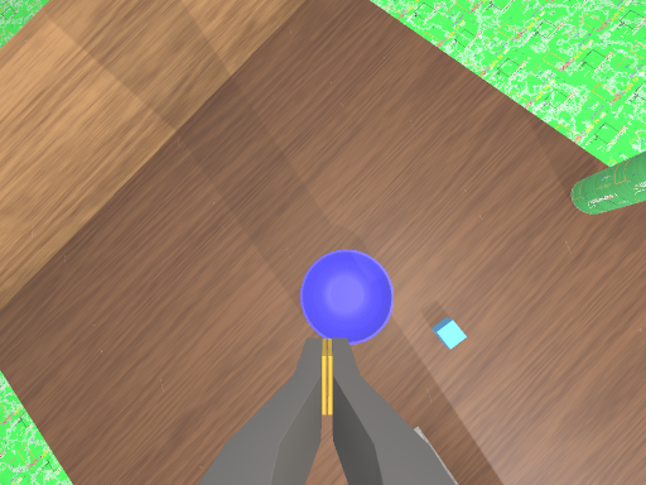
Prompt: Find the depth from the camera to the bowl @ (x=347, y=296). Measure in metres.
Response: 0.41 m

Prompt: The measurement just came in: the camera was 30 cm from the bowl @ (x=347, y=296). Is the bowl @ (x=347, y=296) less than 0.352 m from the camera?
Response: Yes

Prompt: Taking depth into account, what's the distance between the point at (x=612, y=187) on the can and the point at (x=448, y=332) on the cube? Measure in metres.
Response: 0.193 m

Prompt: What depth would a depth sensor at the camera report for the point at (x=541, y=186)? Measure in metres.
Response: 0.294 m

